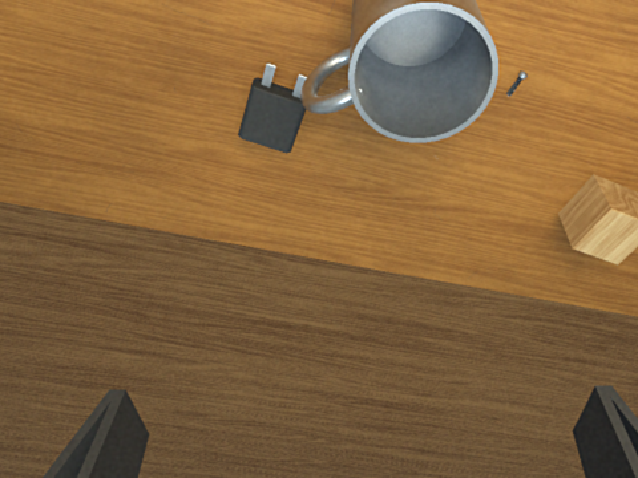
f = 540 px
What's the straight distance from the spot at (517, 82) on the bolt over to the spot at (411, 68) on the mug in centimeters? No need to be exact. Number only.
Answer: 7
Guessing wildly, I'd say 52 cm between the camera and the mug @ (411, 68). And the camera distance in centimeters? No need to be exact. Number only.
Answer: 35
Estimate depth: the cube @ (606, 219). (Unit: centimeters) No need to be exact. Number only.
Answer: 38
